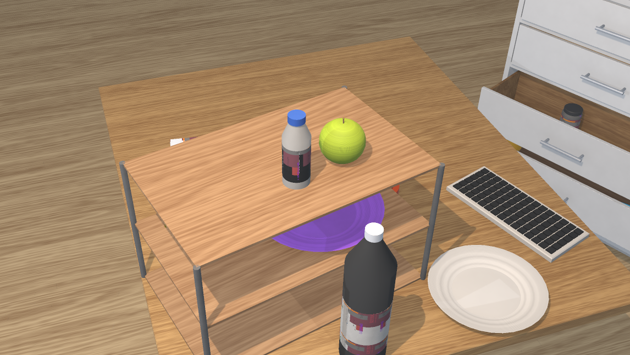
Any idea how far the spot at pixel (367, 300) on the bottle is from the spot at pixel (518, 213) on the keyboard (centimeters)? 59
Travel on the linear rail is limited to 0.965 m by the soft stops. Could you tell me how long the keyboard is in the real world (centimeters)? 30
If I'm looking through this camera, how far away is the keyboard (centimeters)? 162
